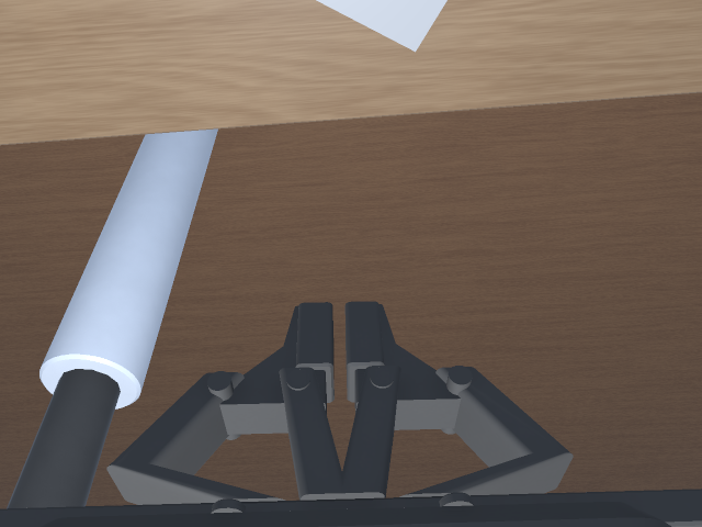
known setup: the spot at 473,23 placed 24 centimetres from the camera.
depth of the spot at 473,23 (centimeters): 24
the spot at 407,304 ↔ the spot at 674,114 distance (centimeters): 56.2
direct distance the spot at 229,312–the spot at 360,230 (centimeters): 34.3
